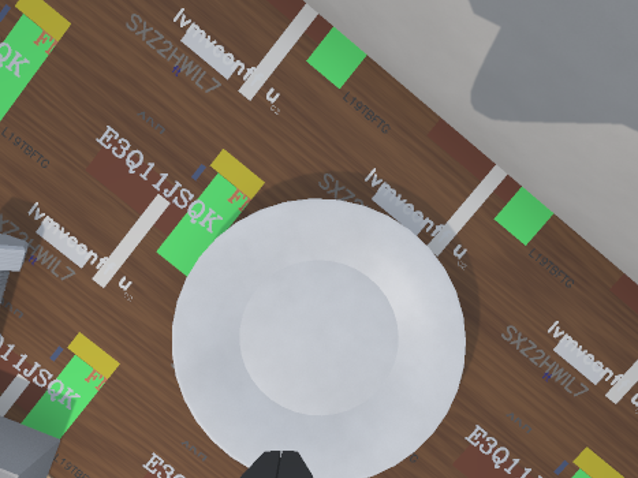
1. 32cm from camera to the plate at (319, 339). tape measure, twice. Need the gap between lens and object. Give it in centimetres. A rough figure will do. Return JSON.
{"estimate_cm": 32}
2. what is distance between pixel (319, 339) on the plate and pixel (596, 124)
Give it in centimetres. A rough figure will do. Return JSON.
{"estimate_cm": 22}
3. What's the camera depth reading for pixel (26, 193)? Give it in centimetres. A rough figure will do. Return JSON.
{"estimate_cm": 32}
